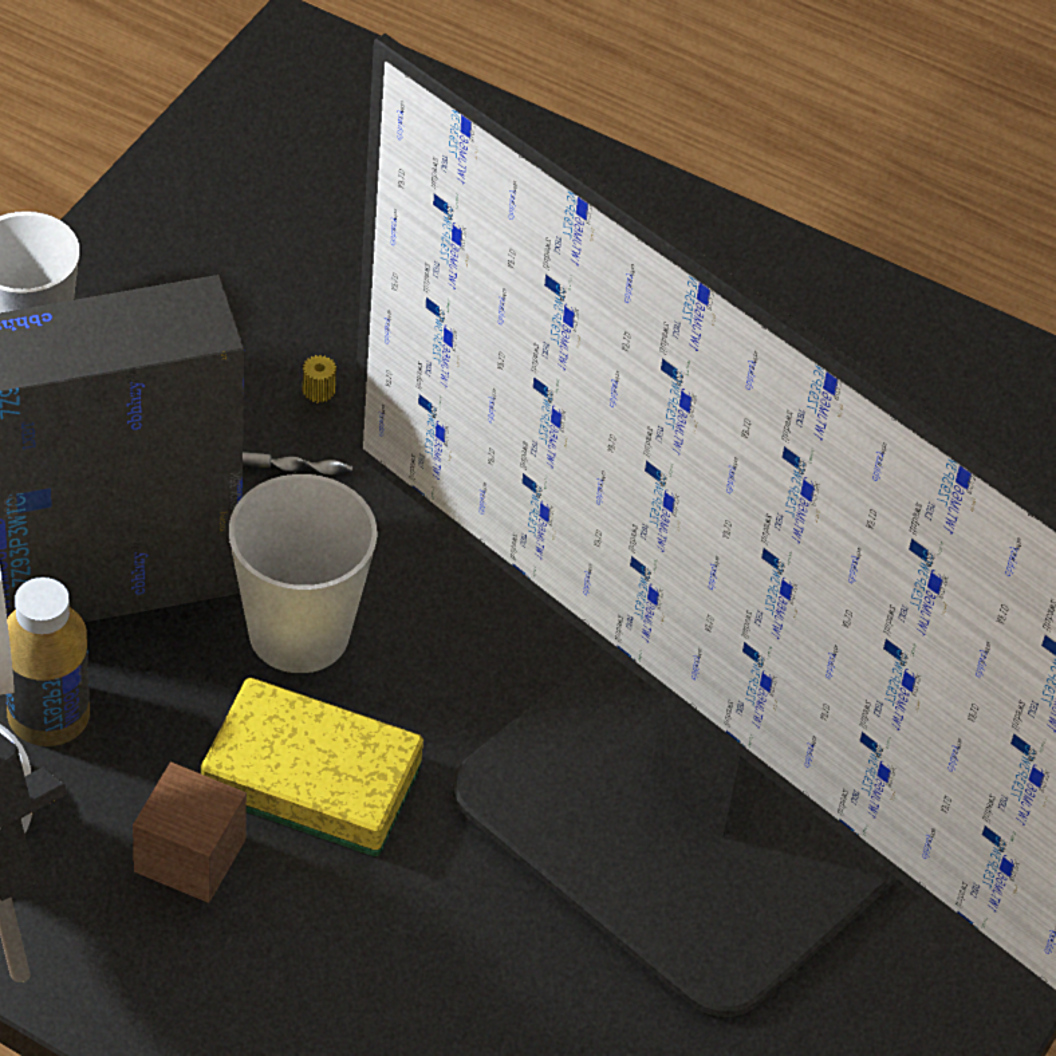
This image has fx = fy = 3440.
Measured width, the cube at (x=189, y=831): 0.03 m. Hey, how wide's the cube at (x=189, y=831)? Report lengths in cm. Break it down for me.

True size = 3.0 cm, as given
There's nothing to calculate: the width is 3.0 cm.
